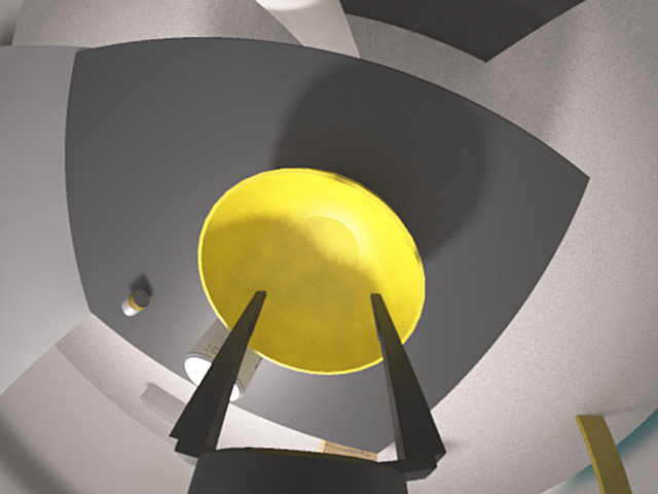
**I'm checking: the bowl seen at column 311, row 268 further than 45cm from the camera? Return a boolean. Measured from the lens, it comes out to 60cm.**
True

